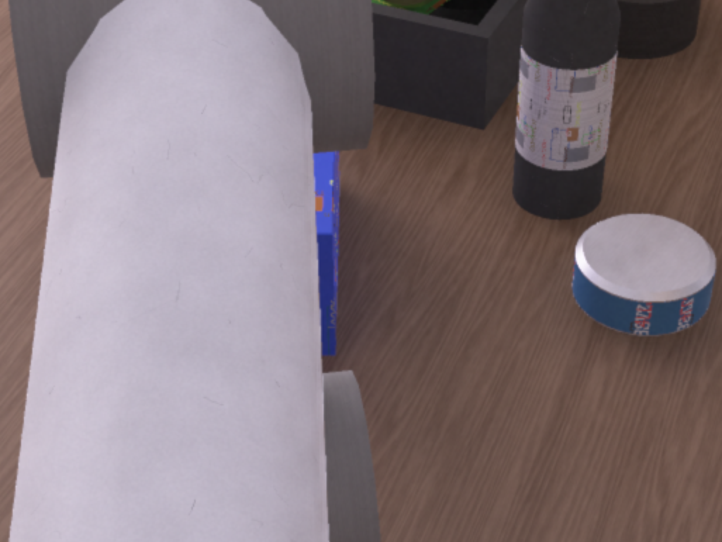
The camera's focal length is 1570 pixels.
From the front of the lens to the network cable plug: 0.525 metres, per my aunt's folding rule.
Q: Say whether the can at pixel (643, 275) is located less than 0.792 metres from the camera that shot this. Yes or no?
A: No.
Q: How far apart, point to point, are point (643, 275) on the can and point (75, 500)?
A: About 0.602 metres.
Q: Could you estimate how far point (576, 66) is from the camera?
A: About 0.963 metres.
